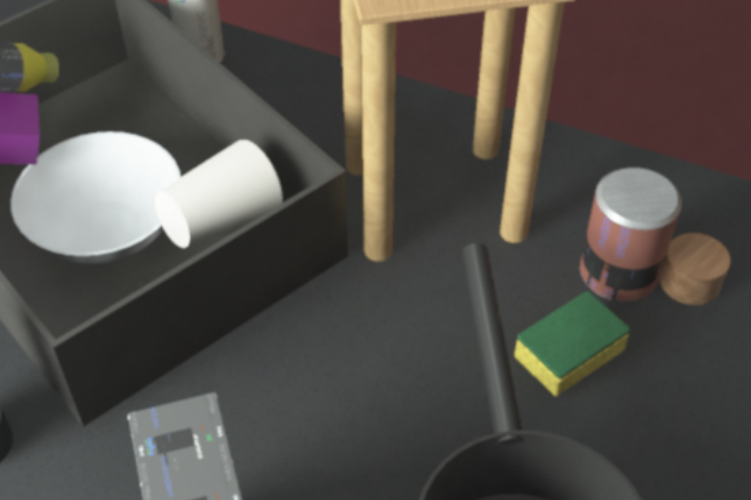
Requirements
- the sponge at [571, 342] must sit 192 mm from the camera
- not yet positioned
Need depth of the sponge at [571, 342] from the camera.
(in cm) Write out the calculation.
Real size ≈ 6.3 cm
Endpoints: (552, 312), (592, 371)
Apparent size = √((592 - 552)² + (371 - 312)²) = 71 px
Focal length ≈ 1110 px
Distance from the camera = focal length · real size / apparent size = 1110 · 6.3 / 71 = 98.5 cm
